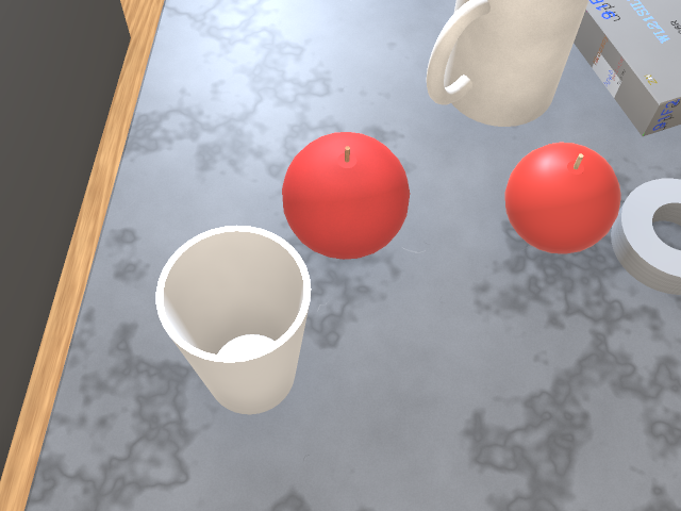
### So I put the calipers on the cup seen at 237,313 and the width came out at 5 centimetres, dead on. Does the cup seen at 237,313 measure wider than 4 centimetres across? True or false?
True.

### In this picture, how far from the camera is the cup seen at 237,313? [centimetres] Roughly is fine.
32 centimetres.

